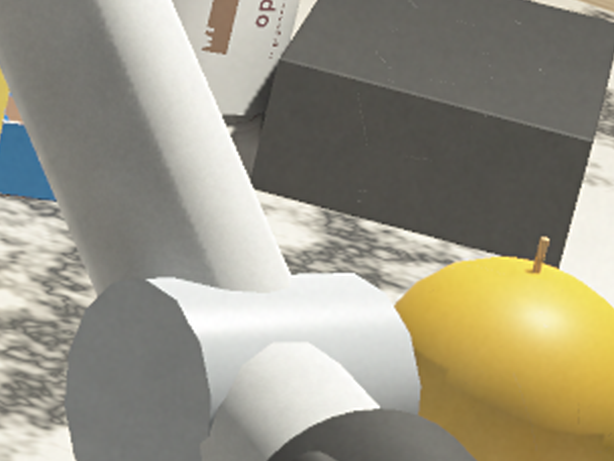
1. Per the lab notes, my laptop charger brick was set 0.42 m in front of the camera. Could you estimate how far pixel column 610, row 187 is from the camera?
1.36 m or so.
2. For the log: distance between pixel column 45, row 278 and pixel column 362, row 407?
Straight line: 0.401 m.
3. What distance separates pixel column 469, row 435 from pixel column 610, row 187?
~0.407 m
